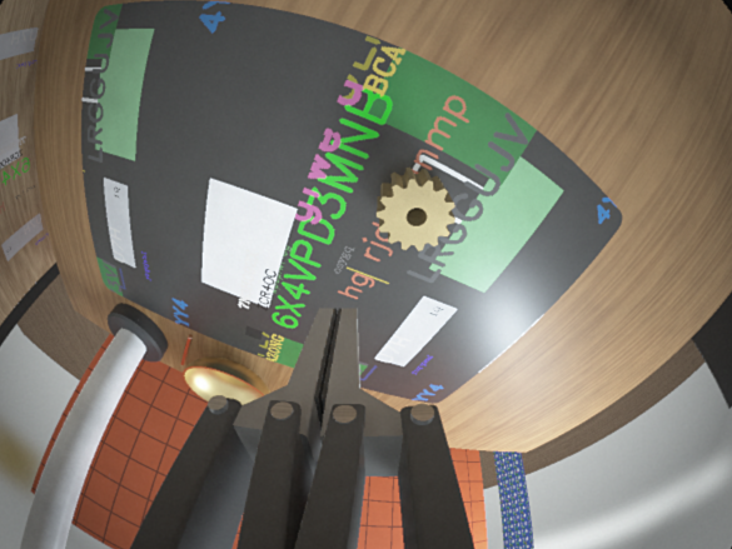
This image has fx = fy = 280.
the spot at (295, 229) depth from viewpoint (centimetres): 18.3
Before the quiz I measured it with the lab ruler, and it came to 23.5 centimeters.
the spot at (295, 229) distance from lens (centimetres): 23.5
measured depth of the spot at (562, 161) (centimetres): 17.9
